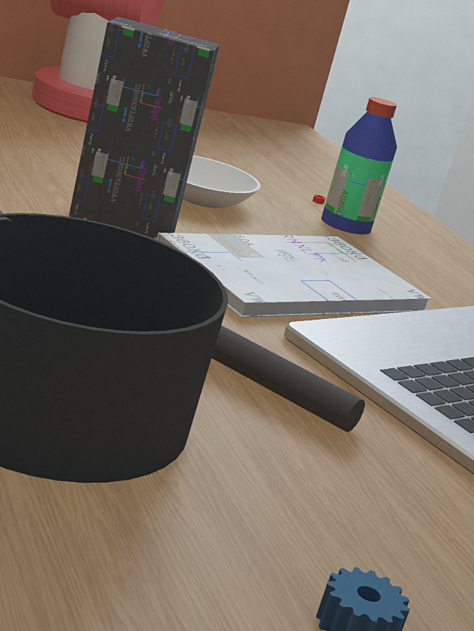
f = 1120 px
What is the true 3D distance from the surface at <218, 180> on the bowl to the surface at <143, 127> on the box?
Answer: Looks like 237mm.
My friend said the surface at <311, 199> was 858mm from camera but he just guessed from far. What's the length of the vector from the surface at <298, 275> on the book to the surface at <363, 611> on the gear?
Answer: I'd say 477mm.
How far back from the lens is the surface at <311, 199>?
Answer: About 1269mm from the camera.
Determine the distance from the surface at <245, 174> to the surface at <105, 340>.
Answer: Somewhere around 635mm.
